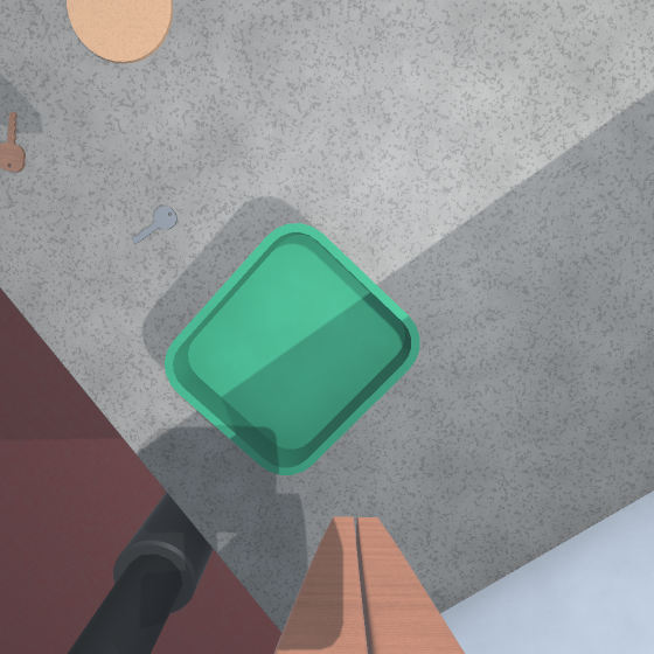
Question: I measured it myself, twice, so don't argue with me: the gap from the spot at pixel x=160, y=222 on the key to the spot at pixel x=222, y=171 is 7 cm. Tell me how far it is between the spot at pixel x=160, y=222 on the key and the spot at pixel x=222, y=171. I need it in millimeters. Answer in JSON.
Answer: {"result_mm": 70}

